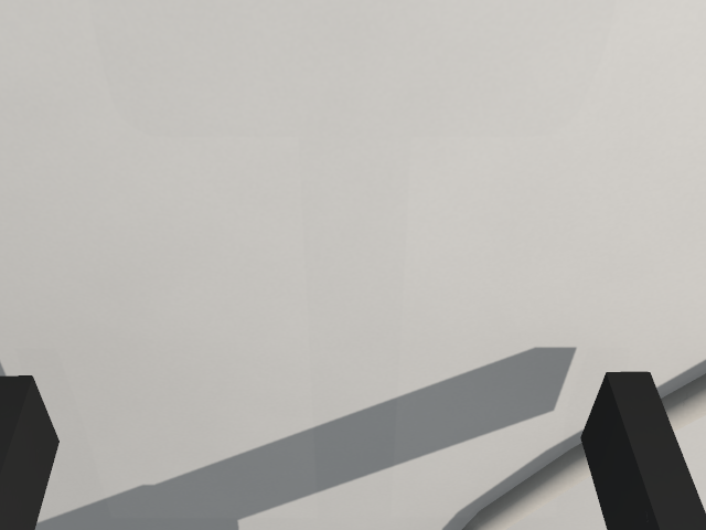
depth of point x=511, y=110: 11.1 cm.
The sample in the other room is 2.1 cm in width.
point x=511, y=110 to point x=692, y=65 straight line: 2.4 cm.
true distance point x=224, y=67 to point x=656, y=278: 8.1 cm.
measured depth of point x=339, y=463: 17.4 cm.
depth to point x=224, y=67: 10.5 cm.
